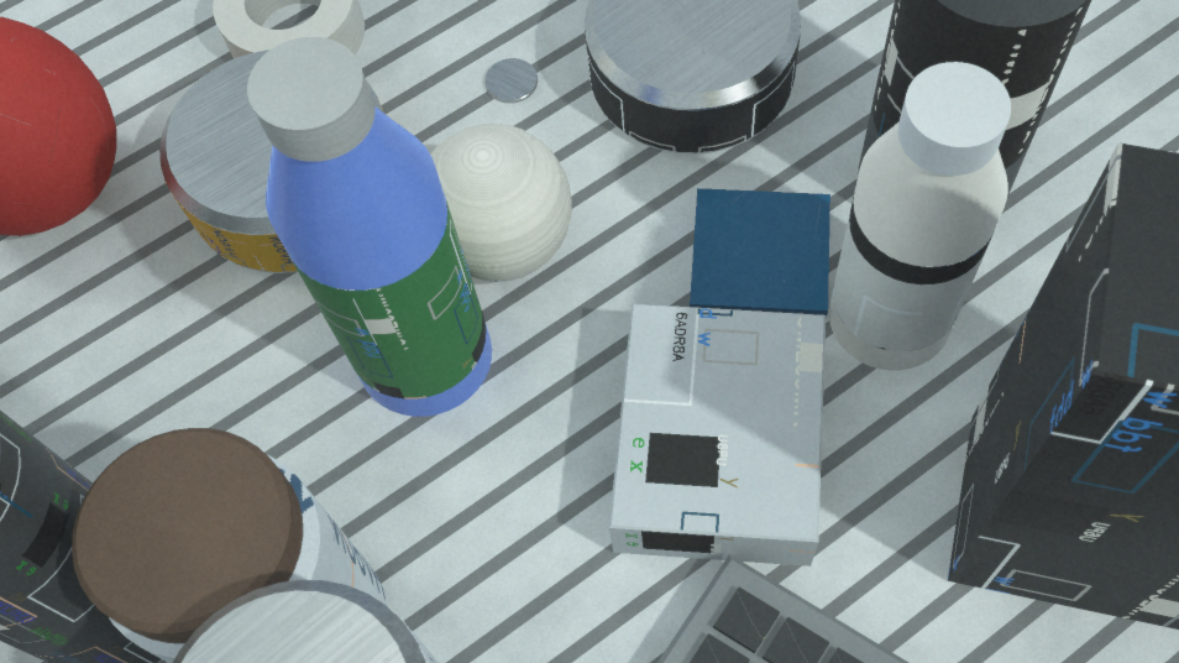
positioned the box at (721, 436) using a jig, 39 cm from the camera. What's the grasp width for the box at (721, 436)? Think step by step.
Depth = 39.0 cm (from the question)
Edges: (619, 427), (820, 440)
Span in the image = √((820 − 619)² + (440 − 427)²) = 201 px
Focal length ≈ 1180 px
Actual span = depth × span in the image / focal length = 39.0 × 201 / 1180 = 6.6 cm
